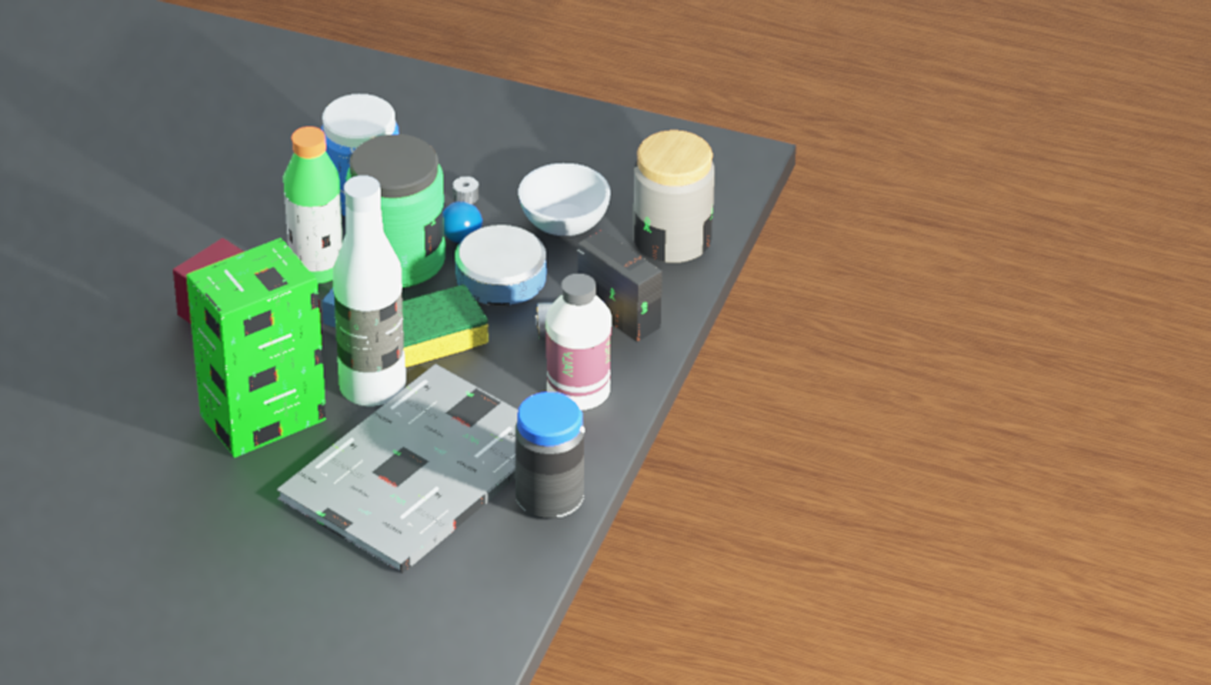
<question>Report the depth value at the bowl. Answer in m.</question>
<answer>3.22</answer>
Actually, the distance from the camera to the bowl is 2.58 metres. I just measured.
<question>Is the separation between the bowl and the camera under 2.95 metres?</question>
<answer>Yep.</answer>
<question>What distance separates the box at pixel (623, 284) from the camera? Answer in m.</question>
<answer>2.44</answer>
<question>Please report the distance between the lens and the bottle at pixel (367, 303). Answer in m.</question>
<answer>2.34</answer>
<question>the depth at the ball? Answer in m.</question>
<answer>2.53</answer>
